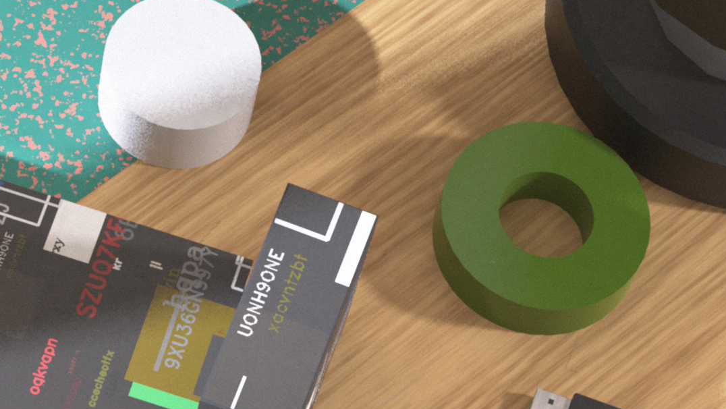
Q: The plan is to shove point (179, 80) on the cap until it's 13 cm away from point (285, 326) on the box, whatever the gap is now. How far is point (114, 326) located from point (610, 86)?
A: ~18.7 cm
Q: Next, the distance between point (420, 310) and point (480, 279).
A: ~2.6 cm
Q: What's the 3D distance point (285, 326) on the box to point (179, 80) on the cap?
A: ~12.7 cm
